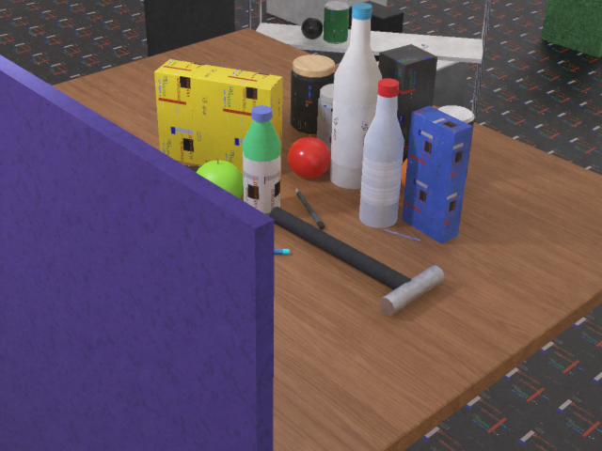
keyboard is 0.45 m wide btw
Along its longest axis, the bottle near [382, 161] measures 0.24 m.
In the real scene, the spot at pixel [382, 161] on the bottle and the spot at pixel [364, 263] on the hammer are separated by 0.16 m, point to point.
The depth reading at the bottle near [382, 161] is 1.35 m.
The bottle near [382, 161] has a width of 0.06 m.
